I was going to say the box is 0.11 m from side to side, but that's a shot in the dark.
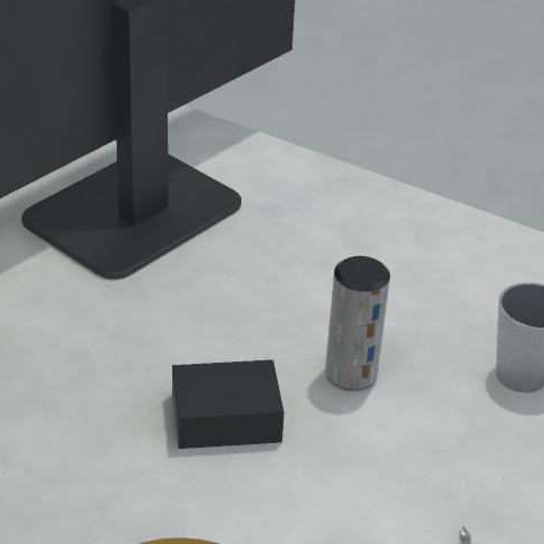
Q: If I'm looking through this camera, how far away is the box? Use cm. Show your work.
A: Real span ≈ 10.1 cm
Opposite edges: (174, 407), (281, 400)
Span in pixels = sqrt((281 - 174)^2 + (407 - 400)^2) = 107 px
Focal length ≈ 1320 px
Distance = focal length * real span / span in pixels = 1320 * 10.1 / 107 = 124.6 cm
